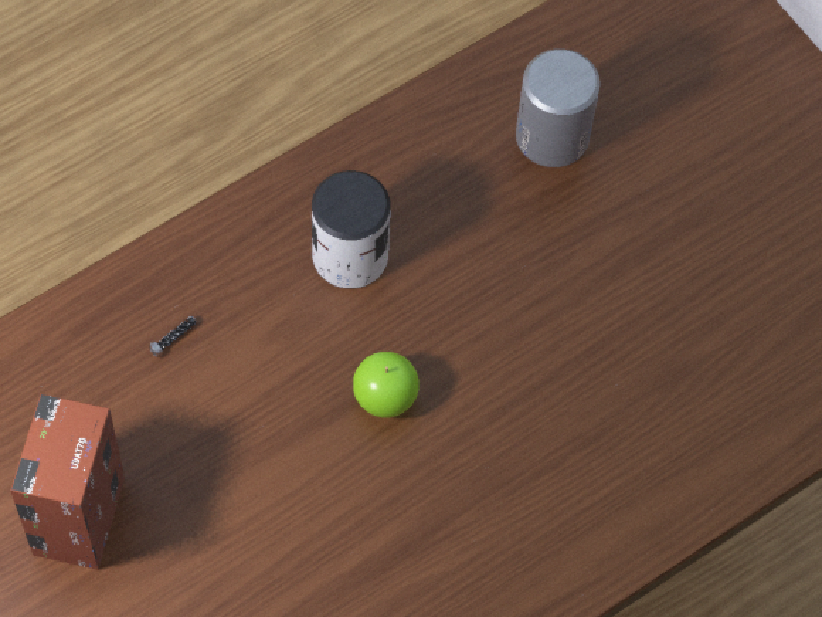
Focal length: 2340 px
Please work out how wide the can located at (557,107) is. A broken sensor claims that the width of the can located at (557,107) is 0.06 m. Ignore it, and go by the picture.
About 0.07 m.

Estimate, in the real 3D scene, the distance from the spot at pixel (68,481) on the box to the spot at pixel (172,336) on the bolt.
It comes to 0.27 m.

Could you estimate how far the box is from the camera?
It's roughly 2.01 m from the lens.

